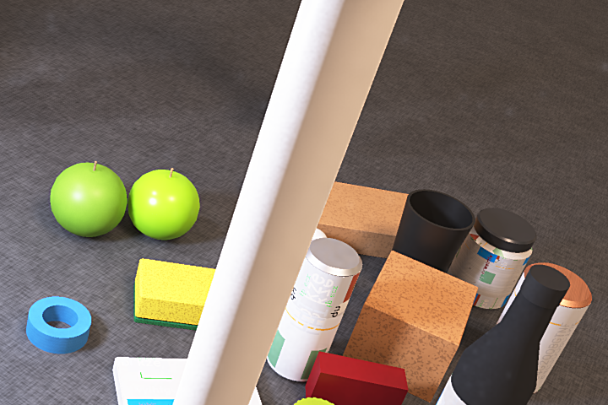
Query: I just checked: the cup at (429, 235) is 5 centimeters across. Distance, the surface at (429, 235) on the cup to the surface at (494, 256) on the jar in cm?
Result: 7.1
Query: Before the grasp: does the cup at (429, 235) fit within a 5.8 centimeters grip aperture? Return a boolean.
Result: True
